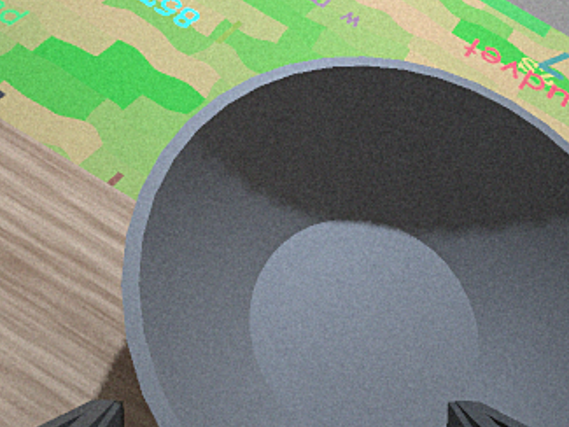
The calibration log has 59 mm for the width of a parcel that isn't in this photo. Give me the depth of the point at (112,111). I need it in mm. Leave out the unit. 167
